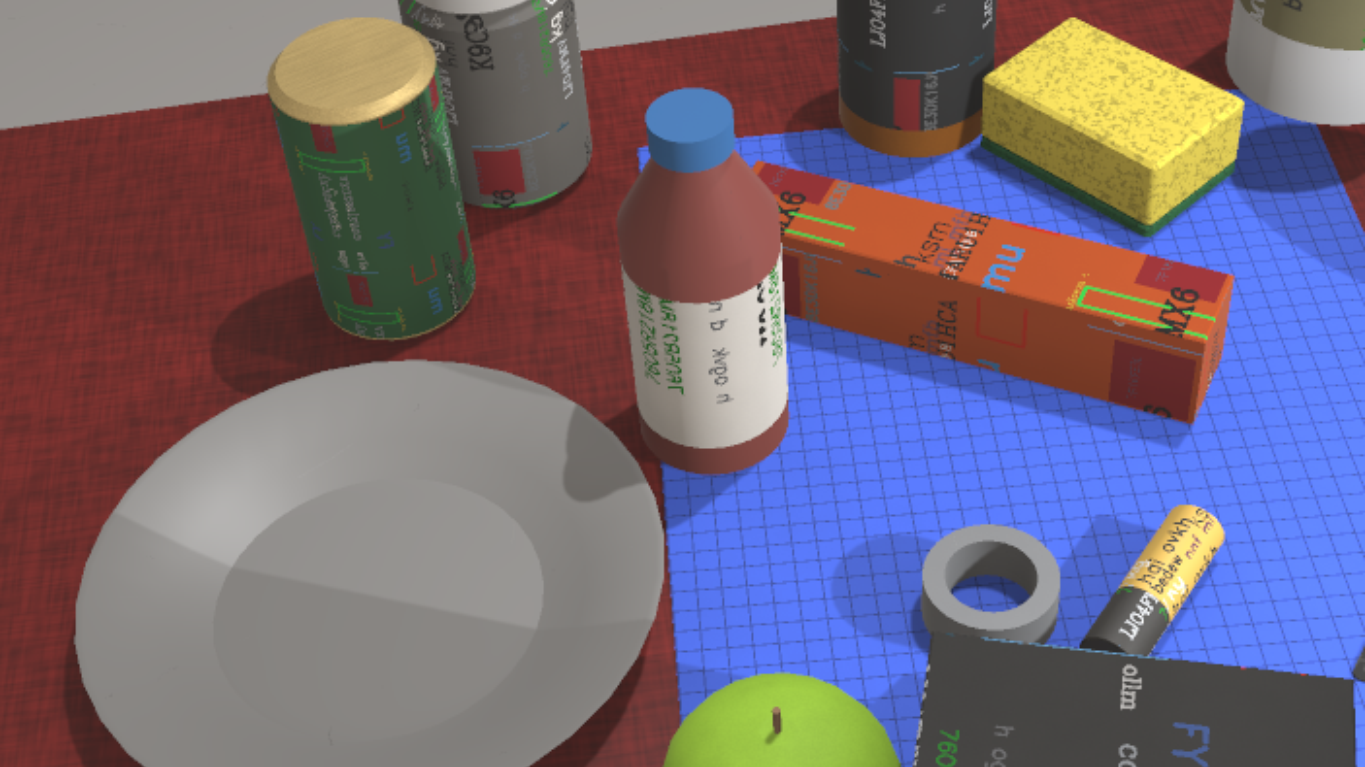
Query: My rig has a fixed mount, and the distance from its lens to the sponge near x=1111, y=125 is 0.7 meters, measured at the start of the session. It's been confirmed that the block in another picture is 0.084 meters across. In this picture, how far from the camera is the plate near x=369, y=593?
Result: About 0.627 meters
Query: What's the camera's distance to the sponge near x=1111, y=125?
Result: 0.7 meters
